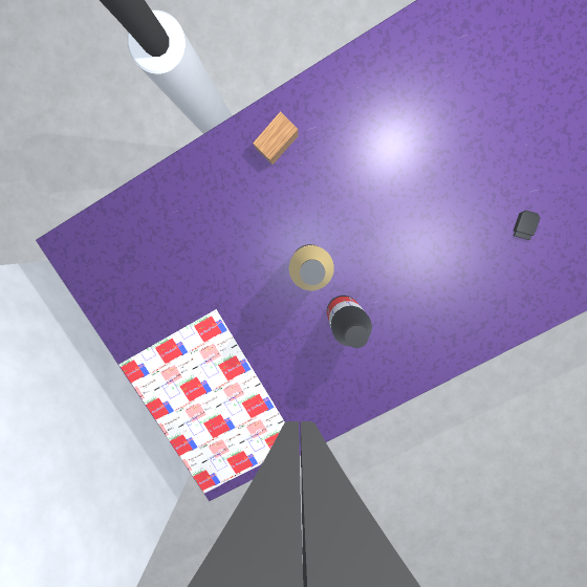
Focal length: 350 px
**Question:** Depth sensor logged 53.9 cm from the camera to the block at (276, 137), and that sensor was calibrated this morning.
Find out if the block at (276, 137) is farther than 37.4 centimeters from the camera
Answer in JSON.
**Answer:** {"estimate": true}

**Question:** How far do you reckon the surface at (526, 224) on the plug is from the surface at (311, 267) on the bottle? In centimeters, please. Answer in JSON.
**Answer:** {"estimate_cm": 40.3}

